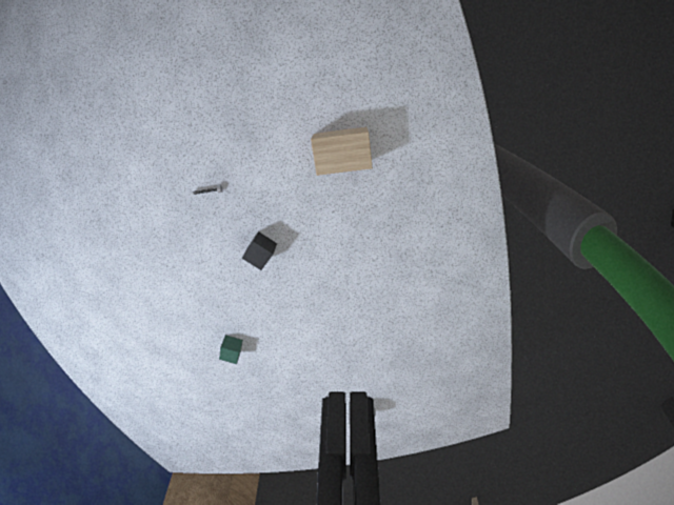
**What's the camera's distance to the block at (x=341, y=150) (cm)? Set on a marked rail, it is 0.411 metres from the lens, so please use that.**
41.1 cm.

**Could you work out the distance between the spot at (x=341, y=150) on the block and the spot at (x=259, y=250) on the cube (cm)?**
Around 18.3 cm.

